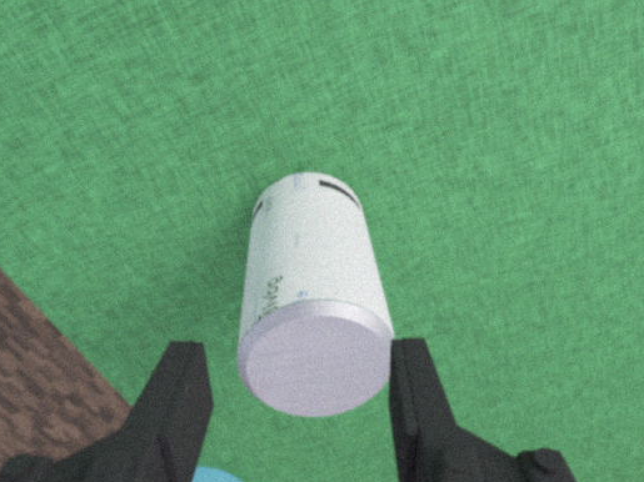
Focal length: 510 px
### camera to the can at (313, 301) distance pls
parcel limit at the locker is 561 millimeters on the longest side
191 millimeters

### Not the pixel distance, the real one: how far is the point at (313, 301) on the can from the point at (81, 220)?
178 millimeters

